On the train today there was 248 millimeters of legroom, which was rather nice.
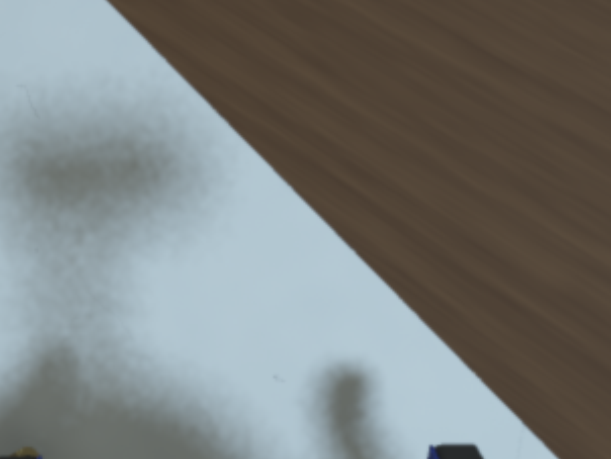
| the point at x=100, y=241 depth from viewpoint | 198 millimeters |
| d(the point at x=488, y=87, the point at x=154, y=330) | 114 millimeters |
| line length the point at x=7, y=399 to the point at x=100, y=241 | 66 millimeters |
